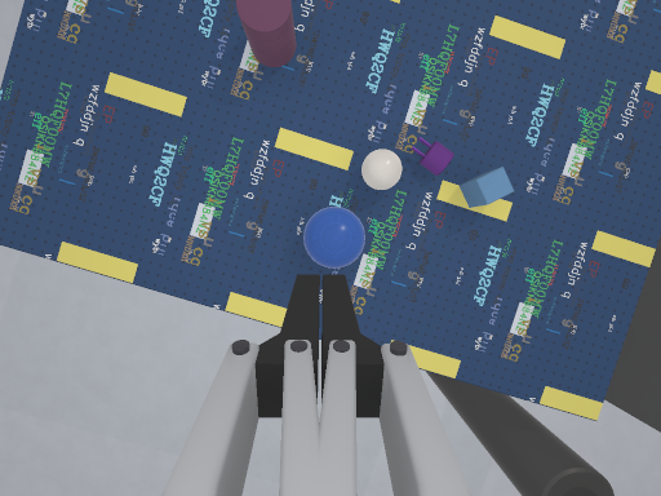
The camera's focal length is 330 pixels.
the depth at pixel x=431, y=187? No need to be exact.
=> approx. 38 cm
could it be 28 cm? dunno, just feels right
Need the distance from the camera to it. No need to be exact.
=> approx. 38 cm
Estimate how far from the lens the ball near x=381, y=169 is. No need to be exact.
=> approx. 34 cm
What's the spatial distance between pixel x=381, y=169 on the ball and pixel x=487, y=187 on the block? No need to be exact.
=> approx. 11 cm
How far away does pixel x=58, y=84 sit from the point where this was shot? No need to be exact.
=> approx. 36 cm
